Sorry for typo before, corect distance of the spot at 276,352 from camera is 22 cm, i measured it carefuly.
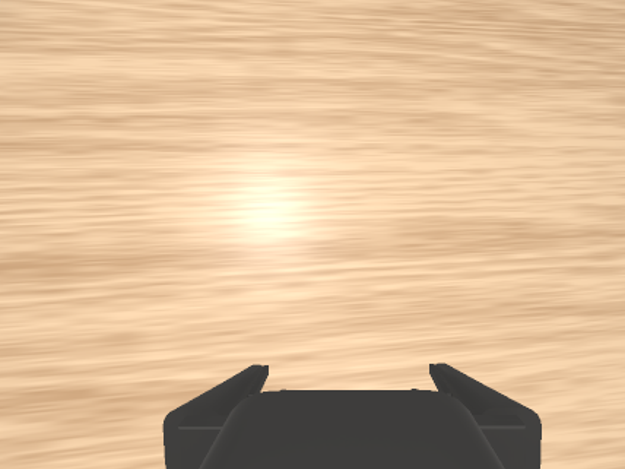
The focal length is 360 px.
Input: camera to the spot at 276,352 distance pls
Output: 22 cm
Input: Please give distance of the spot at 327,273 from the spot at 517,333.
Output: 13 cm
